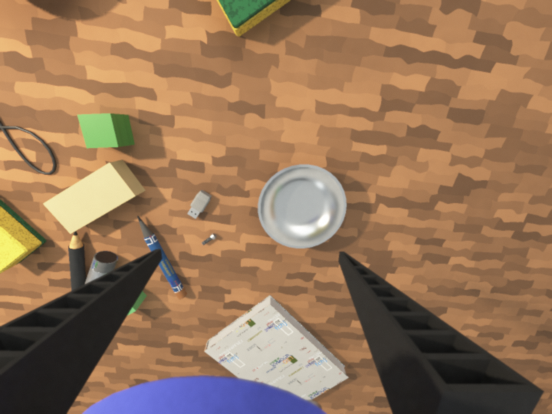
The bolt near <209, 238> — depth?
313 millimetres
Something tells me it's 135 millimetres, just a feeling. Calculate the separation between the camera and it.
313 millimetres
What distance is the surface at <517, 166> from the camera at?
297 millimetres
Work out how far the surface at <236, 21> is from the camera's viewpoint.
220 millimetres
